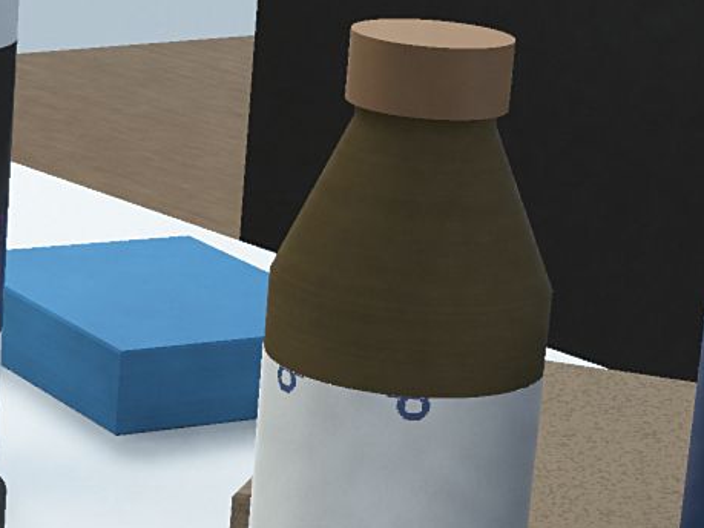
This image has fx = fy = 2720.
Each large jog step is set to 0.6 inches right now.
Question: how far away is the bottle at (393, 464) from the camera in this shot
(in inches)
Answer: 19.4

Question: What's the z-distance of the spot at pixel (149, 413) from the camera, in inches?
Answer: 29.4

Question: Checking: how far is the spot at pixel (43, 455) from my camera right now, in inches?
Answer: 28.4

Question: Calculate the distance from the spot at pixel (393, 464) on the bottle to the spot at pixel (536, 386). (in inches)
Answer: 1.3

